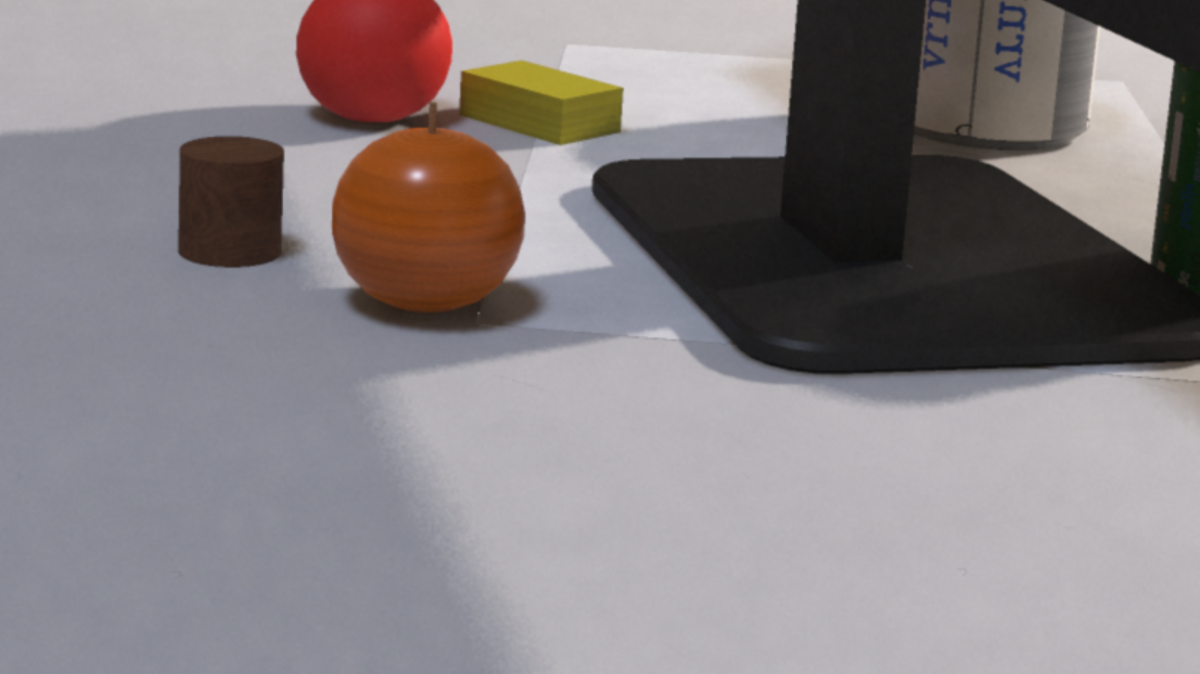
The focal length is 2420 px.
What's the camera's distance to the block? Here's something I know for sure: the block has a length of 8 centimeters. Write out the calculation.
Actual span ≈ 8.0 cm (given)
Endpoints: (460, 80), (619, 123)
Apparent span = √((619 − 460)² + (123 − 80)²) = 165 px
Distance from the camera = focal length × actual span / apparent span = 2420 × 8.0 / 165 = 117.3 cm
